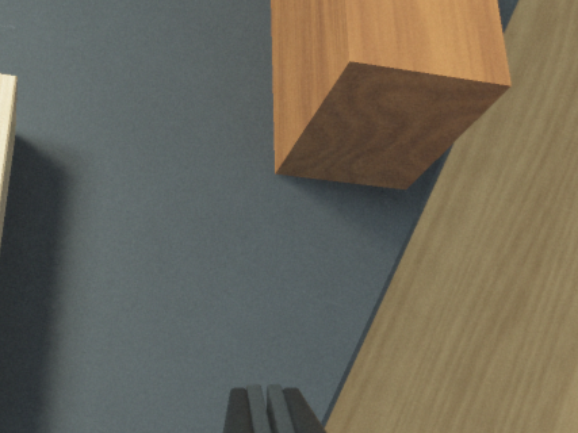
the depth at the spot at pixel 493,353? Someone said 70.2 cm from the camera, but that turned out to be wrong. 95.8 cm
